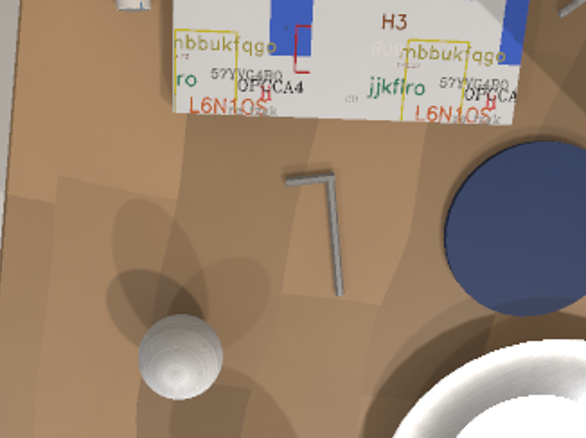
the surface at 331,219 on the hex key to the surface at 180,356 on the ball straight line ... 9.5 cm.
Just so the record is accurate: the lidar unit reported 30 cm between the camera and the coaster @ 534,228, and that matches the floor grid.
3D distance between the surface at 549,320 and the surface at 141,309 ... 20.8 cm.
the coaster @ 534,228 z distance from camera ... 30 cm.
